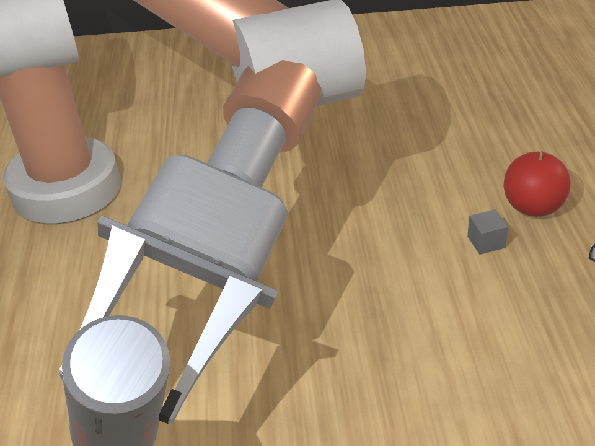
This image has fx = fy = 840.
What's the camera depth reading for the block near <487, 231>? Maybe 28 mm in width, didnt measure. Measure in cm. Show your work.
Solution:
Real size: about 3.8 cm
Edge pixels: (467, 237), (507, 226)
Size in the image = sqrt((507 - 467)^2 + (237 - 226)^2) = 41 px
Depth = focal length * real size / size in the image = 840 * 3.8 / 41 = 77.9 cm
